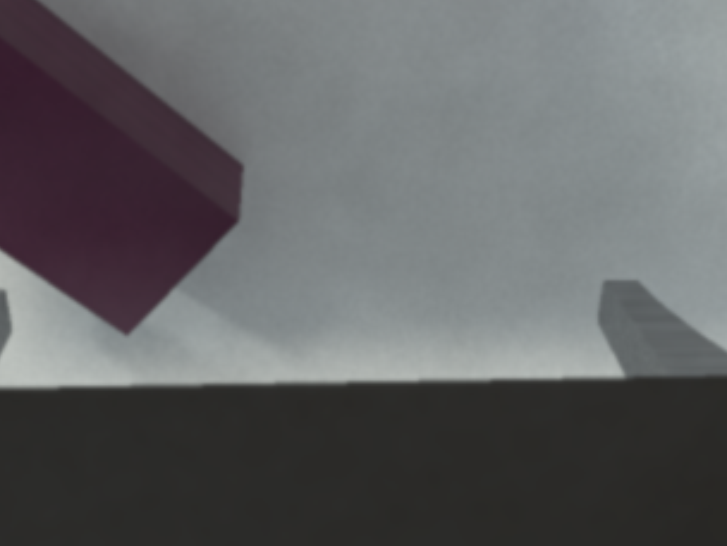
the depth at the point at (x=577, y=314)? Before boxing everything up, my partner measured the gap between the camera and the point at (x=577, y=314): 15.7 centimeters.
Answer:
That's 15.7 centimeters.
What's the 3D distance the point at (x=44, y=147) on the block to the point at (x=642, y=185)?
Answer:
9.1 centimeters
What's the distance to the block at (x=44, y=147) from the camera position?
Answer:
11.3 centimeters.
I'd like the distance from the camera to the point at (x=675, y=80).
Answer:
It's 13.7 centimeters away.
